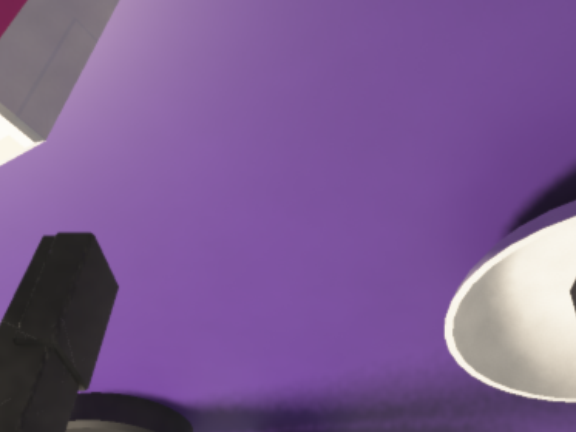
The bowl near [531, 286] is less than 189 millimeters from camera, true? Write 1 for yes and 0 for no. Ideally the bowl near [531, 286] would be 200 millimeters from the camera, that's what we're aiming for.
0
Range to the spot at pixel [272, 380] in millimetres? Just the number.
336
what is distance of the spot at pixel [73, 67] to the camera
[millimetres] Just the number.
90
